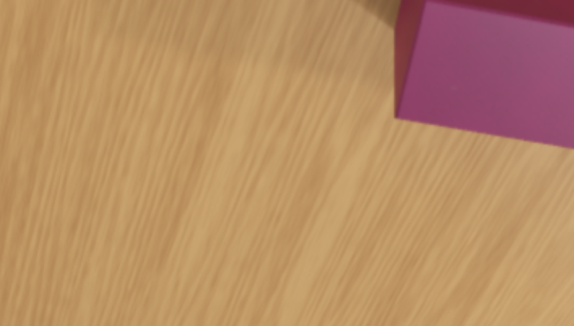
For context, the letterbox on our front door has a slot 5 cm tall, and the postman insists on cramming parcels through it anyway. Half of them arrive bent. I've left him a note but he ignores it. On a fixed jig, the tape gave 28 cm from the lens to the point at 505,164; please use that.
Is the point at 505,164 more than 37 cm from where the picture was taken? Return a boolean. False
